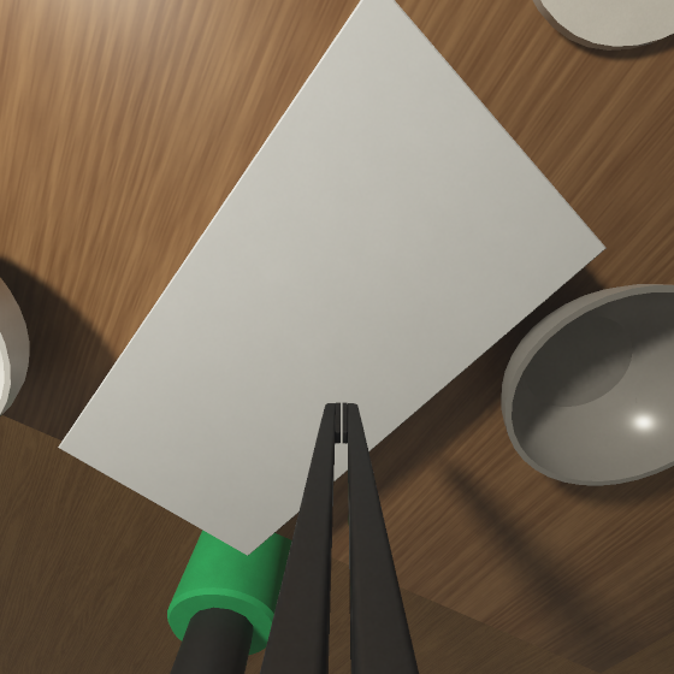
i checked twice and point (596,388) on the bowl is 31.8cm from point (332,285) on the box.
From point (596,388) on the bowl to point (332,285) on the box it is 31.8cm.
